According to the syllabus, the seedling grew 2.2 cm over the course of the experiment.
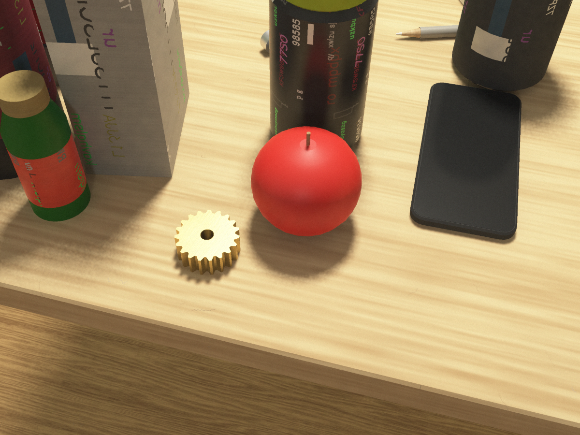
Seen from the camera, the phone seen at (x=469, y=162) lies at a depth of 52 cm.
